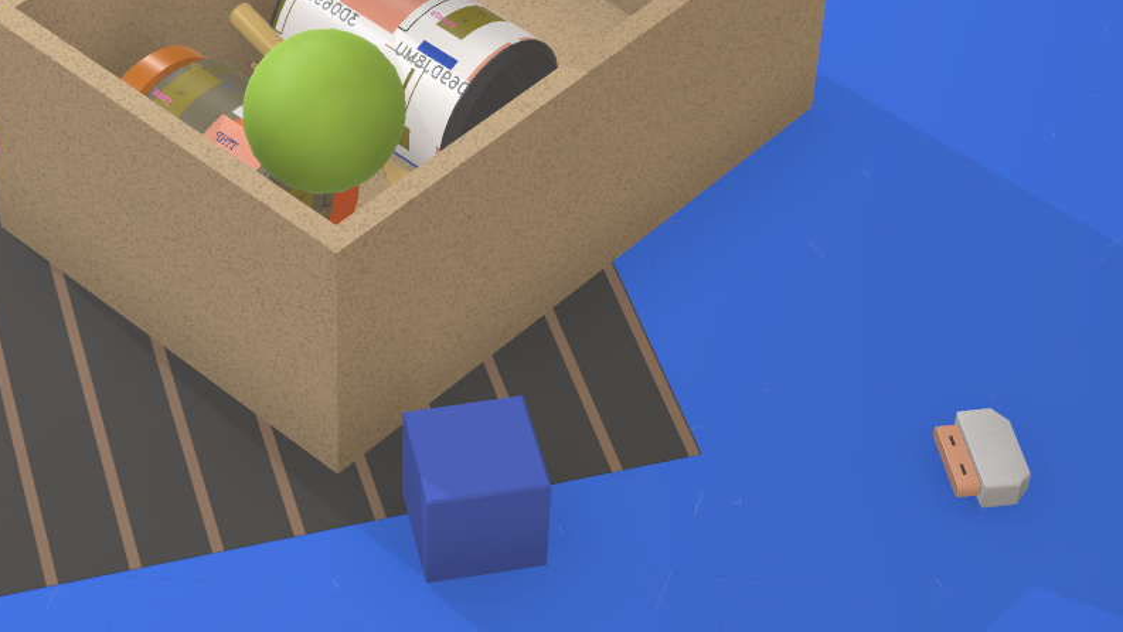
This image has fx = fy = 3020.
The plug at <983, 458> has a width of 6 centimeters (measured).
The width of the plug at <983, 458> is 6 centimeters.
